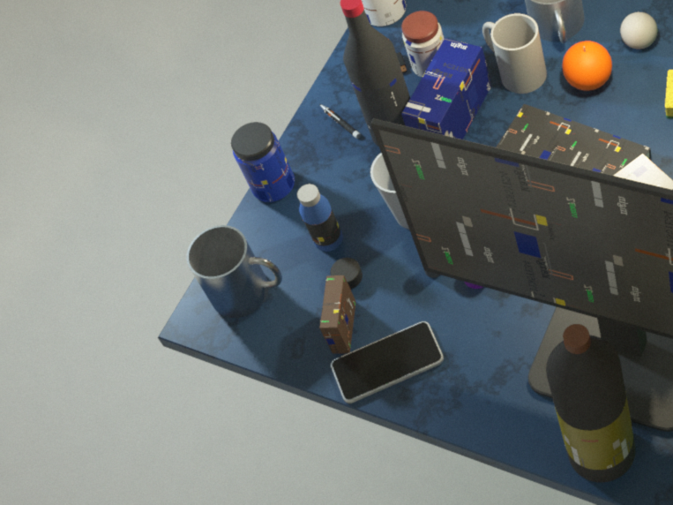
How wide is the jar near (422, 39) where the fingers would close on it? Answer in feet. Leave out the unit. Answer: 0.2
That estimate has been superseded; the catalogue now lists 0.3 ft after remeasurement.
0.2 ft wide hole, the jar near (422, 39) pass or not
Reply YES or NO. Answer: NO
